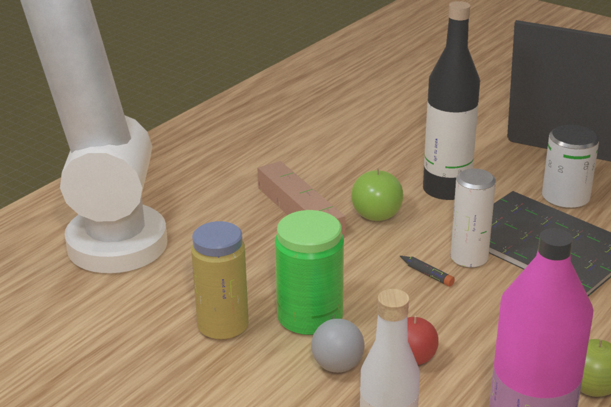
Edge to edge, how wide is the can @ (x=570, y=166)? It measures about 0.07 metres.
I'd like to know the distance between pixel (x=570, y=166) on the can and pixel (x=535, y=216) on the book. Around 0.09 metres, point to point.
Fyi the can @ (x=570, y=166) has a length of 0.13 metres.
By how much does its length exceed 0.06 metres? It works out to 0.07 metres.
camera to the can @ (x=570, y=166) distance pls 1.6 metres from the camera.
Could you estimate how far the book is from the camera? 1.6 metres from the camera.
